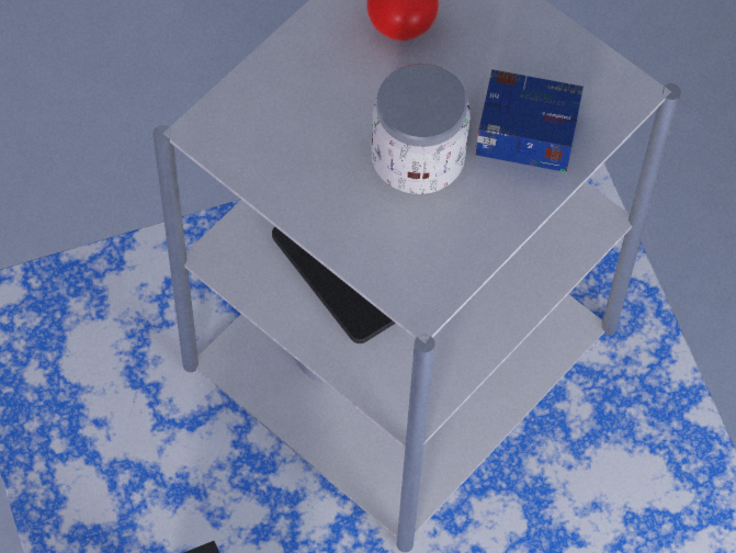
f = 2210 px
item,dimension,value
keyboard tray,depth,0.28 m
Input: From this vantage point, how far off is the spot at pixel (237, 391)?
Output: Around 2.46 m
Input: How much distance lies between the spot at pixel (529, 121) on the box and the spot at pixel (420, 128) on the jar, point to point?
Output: Around 0.12 m
